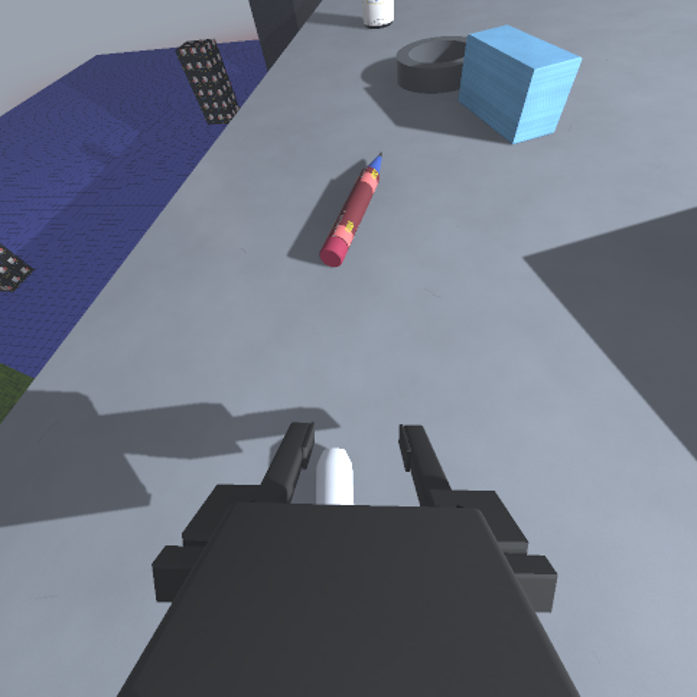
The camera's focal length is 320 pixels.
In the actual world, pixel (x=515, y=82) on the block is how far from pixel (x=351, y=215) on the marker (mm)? 197
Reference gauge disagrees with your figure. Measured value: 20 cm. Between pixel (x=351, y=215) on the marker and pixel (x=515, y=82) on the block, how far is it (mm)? 200
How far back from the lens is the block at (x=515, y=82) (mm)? 277
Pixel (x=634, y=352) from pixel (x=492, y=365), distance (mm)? 80
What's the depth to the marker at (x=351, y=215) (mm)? 248
